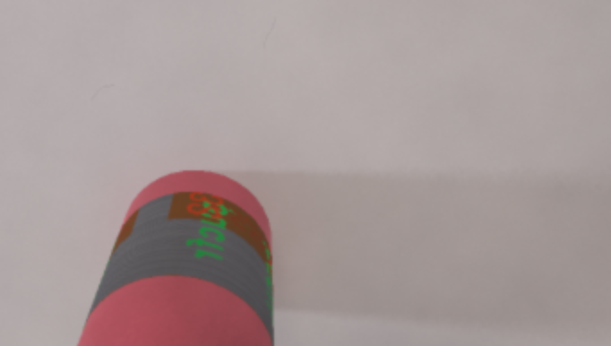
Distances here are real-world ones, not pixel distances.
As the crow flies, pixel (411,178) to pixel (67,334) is 11.6 cm.
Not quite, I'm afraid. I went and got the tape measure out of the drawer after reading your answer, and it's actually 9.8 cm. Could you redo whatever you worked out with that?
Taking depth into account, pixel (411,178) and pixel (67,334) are 9.8 cm apart.
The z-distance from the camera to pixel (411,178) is 18.7 cm.
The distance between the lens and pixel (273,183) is 18.6 cm.
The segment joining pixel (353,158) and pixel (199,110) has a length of 3.8 cm.
